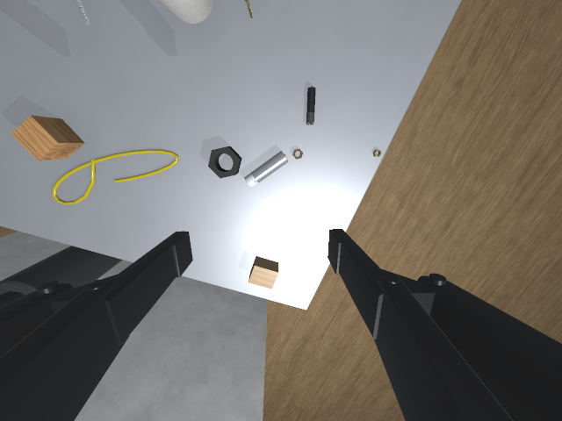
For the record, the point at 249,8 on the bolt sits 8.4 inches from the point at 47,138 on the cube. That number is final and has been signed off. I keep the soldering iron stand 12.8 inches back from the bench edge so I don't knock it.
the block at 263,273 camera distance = 9.5 inches.
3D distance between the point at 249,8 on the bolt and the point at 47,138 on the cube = 8.4 inches.
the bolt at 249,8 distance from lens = 7 inches.
